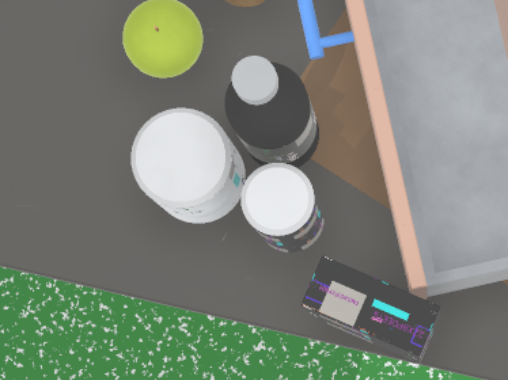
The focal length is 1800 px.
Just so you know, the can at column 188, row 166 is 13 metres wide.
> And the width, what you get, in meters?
About 0.07 metres, going by the photo. Is 13 metres a typo?
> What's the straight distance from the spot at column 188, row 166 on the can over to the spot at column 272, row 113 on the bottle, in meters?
Around 0.1 metres
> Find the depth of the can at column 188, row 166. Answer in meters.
Around 1.31 metres
